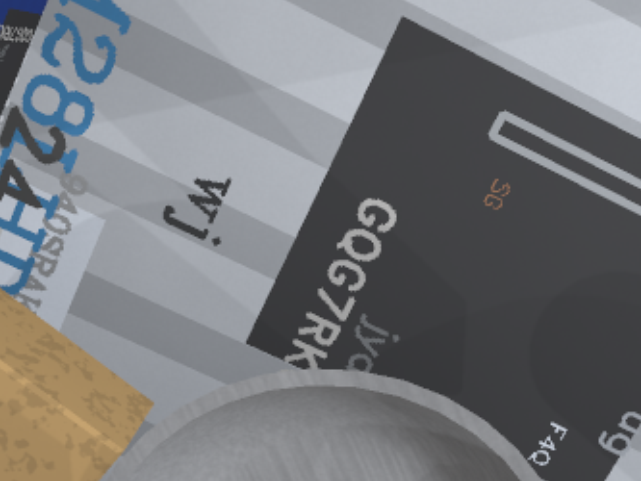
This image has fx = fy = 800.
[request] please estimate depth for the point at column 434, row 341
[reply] roughly 15.8 centimetres
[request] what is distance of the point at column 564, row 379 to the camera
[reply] roughly 15.8 centimetres
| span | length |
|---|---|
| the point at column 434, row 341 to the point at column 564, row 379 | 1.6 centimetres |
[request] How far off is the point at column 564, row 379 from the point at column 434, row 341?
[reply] 1.6 centimetres
